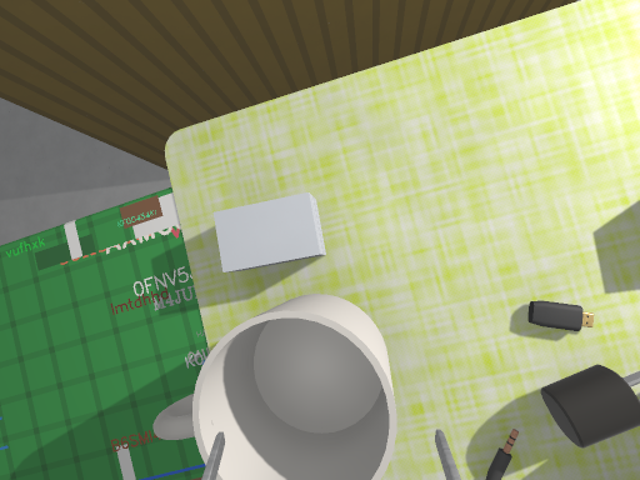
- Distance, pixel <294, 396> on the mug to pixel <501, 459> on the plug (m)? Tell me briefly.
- Roughly 0.122 metres in a straight line.
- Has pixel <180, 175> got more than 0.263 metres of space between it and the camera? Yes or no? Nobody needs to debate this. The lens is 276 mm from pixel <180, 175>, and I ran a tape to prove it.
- Yes.
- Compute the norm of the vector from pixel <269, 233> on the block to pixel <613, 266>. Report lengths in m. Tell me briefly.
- It comes to 0.212 metres.
